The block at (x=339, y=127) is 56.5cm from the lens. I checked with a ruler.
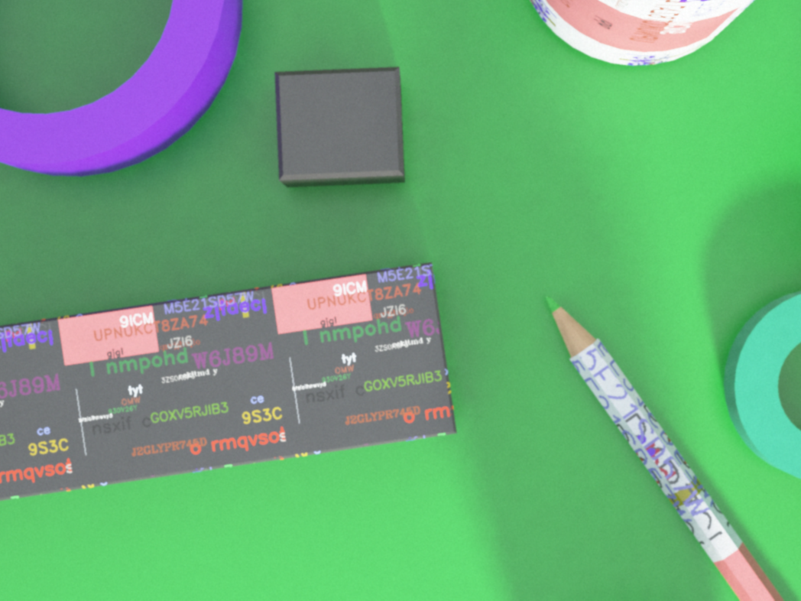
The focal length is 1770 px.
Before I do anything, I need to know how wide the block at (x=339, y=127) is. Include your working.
Depth ≈ 56.5 cm (from the question)
Opposite edges: (276, 129), (402, 124)
Size in pixels = √((402 - 276)² + (129 - 124)²) = 126 px
True size = depth · size in pixels / focal length = 56.5 · 126 / 1770 = 4.0 cm
